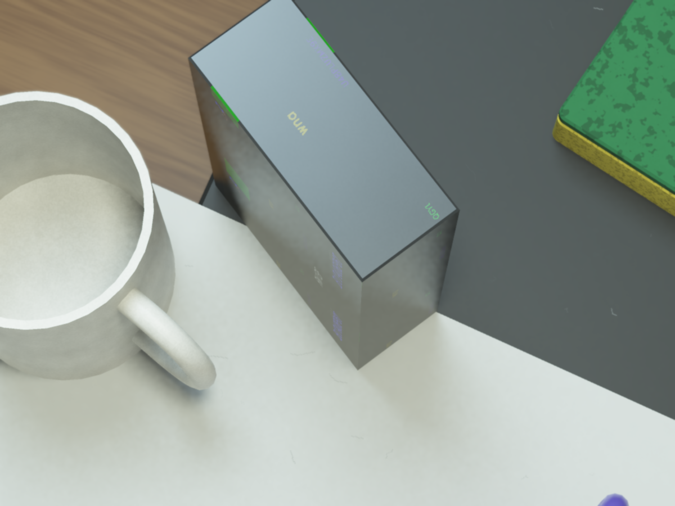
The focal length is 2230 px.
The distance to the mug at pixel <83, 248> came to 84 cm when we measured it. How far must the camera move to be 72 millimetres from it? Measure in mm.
768 millimetres
